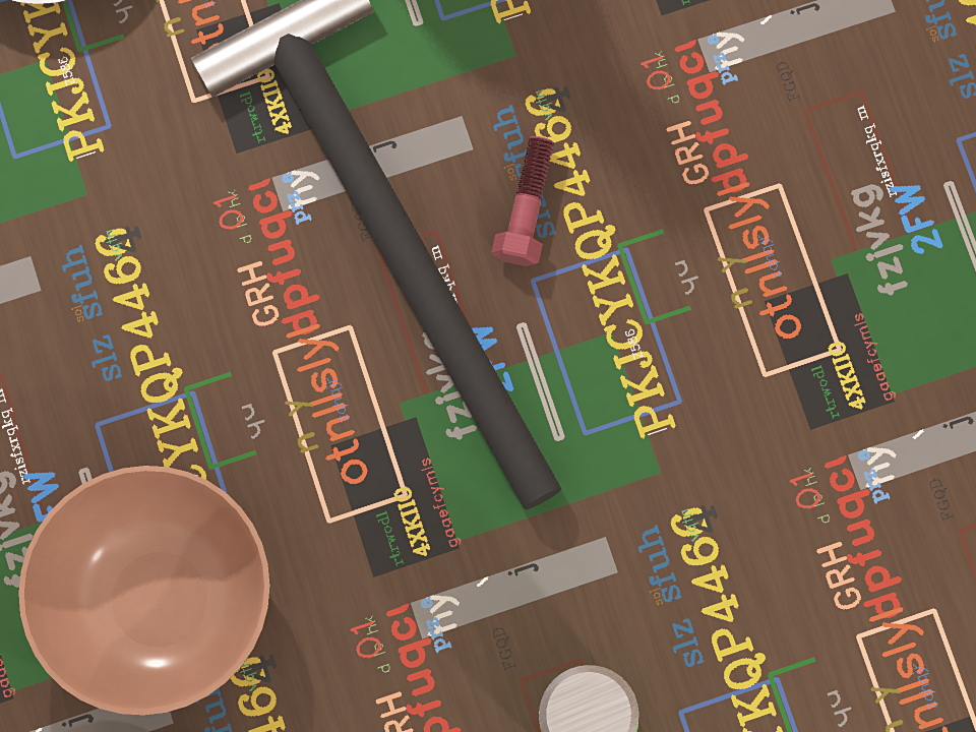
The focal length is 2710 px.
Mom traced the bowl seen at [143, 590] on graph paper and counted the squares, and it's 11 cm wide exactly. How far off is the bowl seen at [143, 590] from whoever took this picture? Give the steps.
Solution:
Actual size ≈ 11.0 cm (your figure)
Opposite edges: (54, 680), (233, 501)
Size in the image = √((233 - 54)² + (680 - 501)²) = 253 px
Distance = focal length × actual size / size in the image = 2710 × 11.0 / 253 = 117.8 cm
